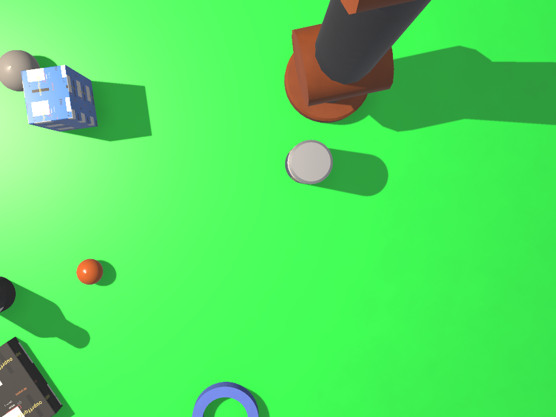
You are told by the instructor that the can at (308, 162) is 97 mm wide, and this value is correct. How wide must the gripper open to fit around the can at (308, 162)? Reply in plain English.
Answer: For the can at (308, 162), the width is 97 mm.
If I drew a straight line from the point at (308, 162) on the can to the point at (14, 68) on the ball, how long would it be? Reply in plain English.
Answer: From the point at (308, 162) on the can to the point at (14, 68) on the ball it is 678 mm.
